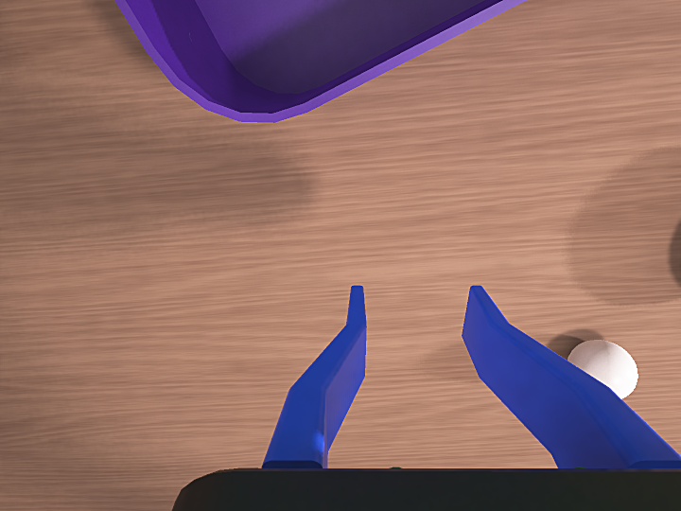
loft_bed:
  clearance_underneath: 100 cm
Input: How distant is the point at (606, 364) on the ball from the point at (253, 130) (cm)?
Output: 27.7
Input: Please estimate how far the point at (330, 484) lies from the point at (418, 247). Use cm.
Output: 21.6
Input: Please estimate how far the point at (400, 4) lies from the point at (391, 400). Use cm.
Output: 28.3
